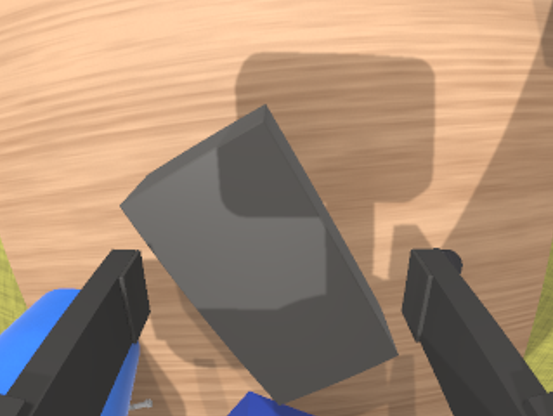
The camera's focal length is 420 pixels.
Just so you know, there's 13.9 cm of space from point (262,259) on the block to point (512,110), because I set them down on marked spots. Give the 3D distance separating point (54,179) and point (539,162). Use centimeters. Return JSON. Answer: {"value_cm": 25}
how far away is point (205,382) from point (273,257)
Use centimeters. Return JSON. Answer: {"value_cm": 12.6}
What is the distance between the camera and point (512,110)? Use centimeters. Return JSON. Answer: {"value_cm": 17.7}
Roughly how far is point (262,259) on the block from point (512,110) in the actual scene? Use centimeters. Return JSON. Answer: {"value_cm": 13.9}
